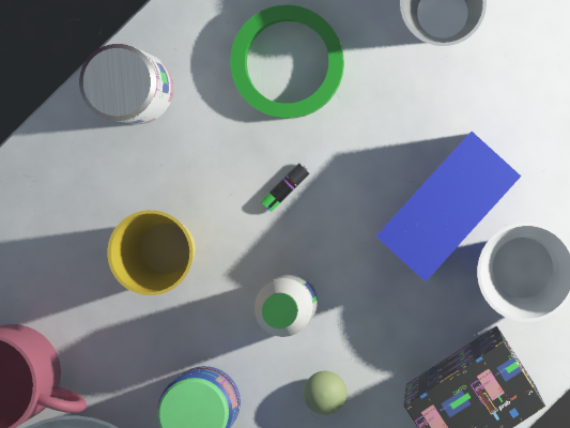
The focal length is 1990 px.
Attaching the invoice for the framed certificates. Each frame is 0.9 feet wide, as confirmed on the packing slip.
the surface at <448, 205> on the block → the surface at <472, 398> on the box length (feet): 0.6
